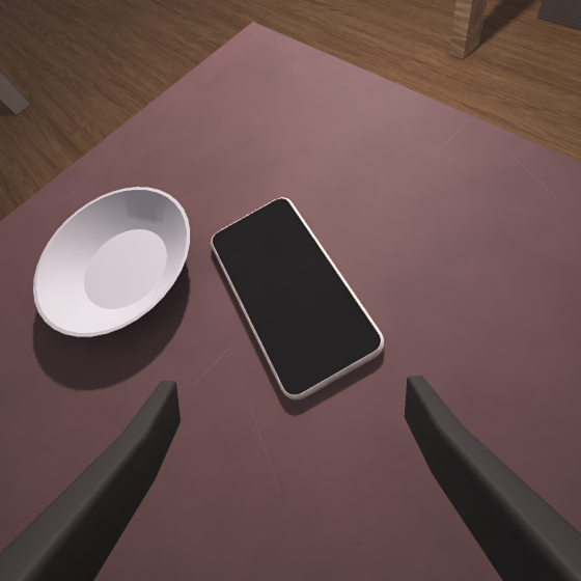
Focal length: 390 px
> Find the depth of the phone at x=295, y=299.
287 millimetres
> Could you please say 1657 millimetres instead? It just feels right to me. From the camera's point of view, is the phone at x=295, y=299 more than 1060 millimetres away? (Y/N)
N
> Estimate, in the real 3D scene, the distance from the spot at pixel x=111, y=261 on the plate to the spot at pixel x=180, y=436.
170 millimetres
